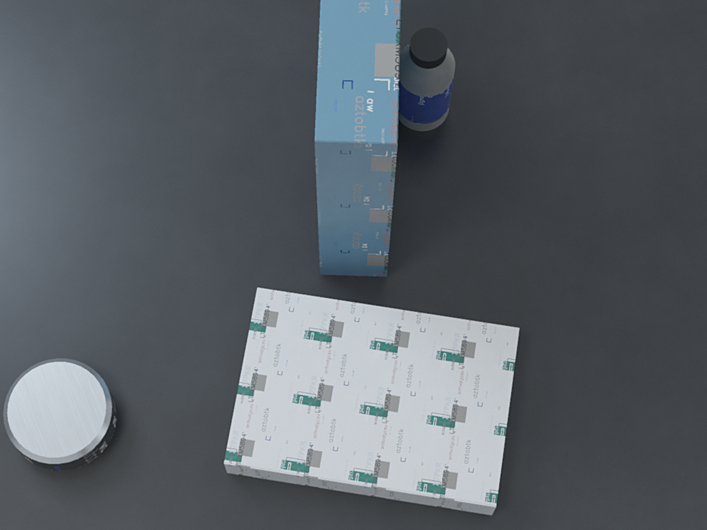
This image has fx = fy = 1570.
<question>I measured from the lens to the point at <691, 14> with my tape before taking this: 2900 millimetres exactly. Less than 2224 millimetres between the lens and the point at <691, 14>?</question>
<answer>No.</answer>
